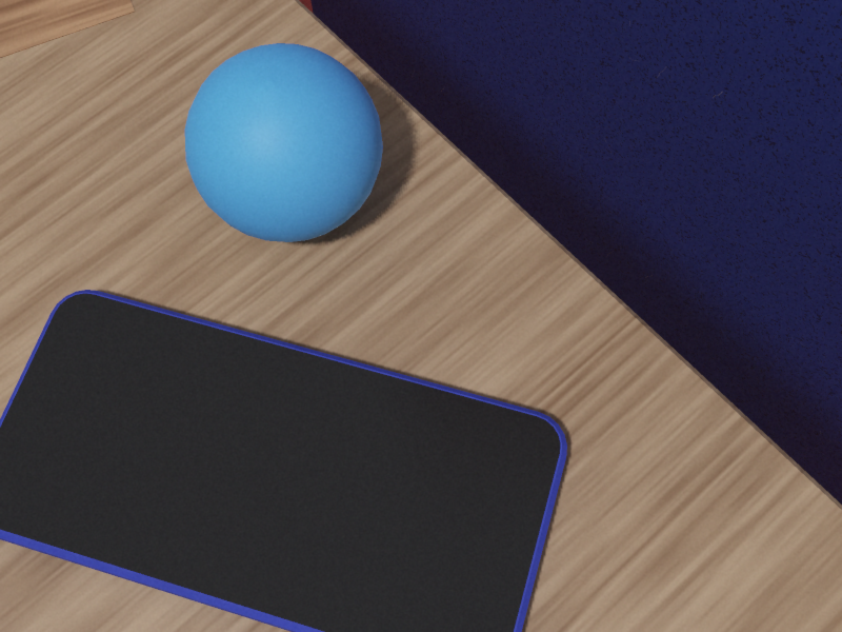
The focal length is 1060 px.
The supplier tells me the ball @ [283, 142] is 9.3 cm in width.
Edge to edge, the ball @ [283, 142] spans 9.3 cm.
